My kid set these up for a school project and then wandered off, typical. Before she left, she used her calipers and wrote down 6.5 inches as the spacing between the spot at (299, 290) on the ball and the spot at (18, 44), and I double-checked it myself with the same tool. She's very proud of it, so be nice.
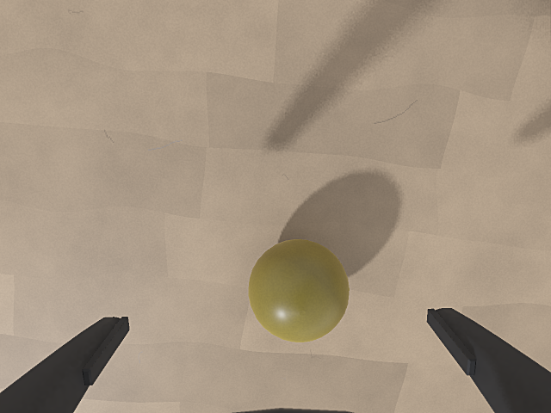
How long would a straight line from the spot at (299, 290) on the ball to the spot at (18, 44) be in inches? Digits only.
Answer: 6.5
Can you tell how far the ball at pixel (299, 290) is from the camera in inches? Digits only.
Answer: 5.9
